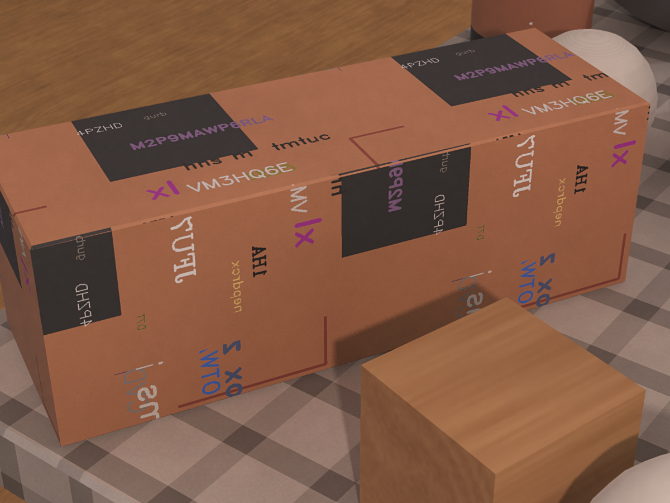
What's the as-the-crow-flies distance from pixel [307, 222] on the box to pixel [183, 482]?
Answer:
Roughly 8.5 cm.
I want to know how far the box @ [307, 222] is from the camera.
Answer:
Estimated at 38.4 cm.
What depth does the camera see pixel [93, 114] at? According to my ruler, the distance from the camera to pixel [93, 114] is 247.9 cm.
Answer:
247.9 cm from the camera.
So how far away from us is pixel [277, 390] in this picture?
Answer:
Depth: 40.9 cm.
